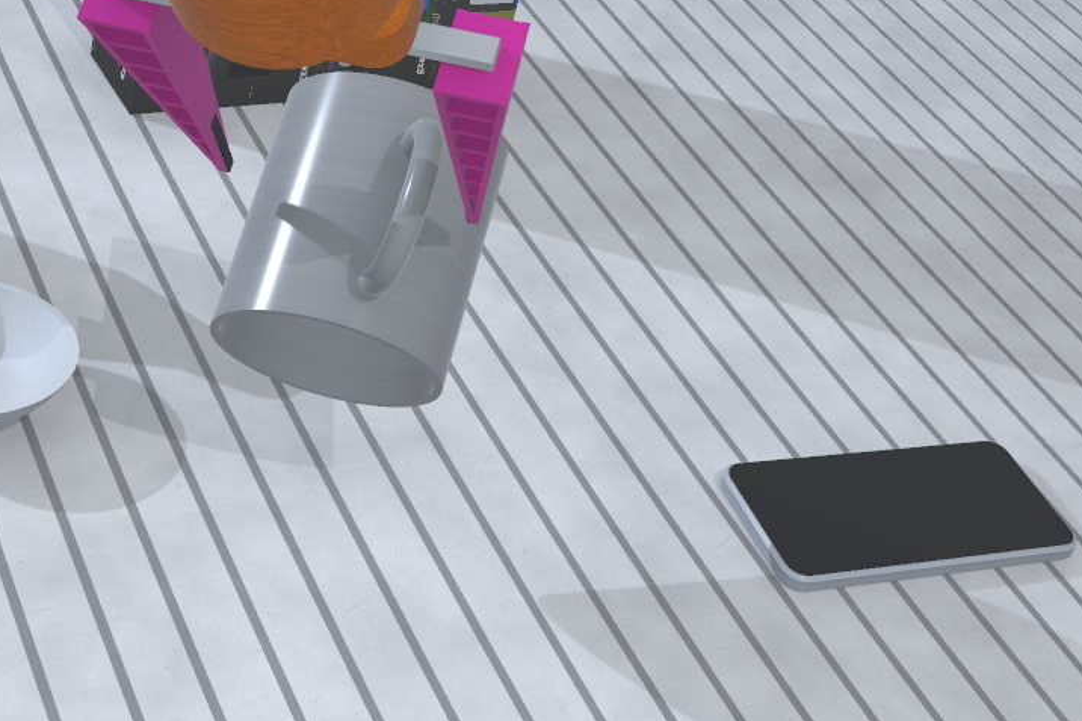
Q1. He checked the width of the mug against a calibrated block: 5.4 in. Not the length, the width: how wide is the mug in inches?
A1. 5.4 in

